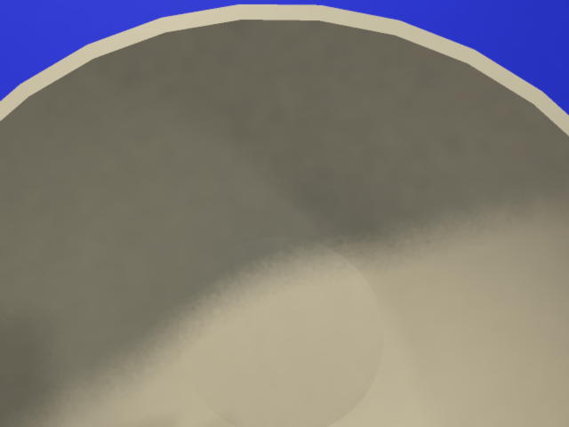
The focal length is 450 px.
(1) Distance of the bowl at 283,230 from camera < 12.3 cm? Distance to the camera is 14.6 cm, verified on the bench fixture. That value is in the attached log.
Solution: No.
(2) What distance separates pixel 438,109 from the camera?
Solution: Along the camera's viewing axis, pixel 438,109 is 10.2 cm out.
